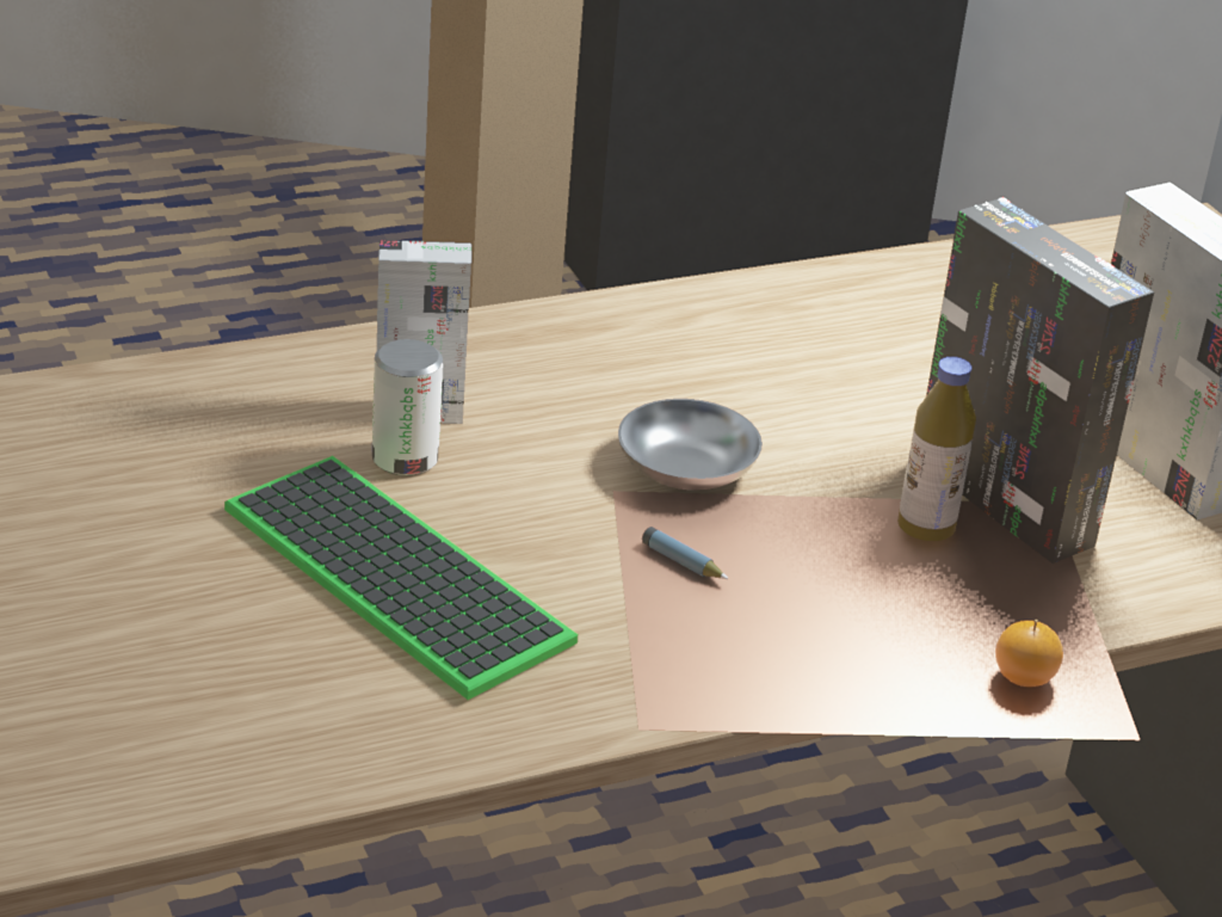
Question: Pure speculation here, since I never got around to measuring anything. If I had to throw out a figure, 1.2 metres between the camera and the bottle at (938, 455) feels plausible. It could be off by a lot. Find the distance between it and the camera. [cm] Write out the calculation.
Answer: Actual size ≈ 5.6 cm
Edges: (910, 443), (969, 454)
Size in pixels = √((969 - 910)² + (454 - 443)²) = 60 px
Focal length ≈ 2440 px
Distance = focal length × actual size / size in pixels = 2440 × 5.6 / 60 = 227.7 cm
